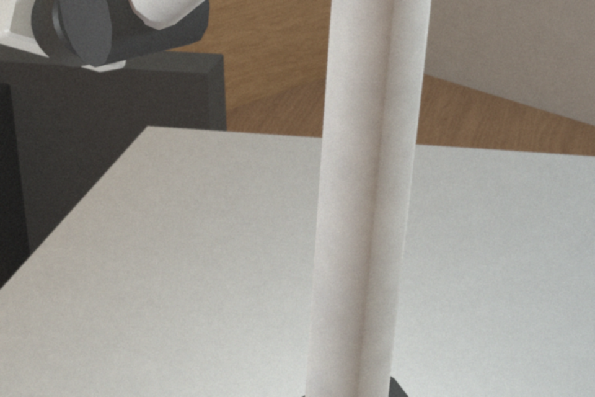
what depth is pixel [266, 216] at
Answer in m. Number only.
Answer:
1.618
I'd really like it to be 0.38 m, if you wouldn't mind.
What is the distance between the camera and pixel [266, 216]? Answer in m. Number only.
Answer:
1.618
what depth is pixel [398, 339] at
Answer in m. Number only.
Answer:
1.343
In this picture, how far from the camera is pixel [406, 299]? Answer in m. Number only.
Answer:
1.418
